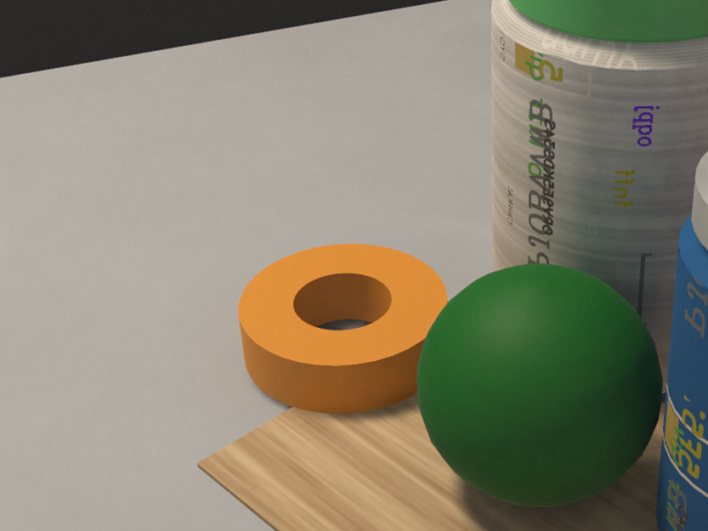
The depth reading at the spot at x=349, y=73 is 0.63m.
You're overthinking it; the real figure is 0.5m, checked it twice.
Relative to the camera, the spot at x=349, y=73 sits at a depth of 0.5m.
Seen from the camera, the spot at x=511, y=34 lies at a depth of 0.3m.
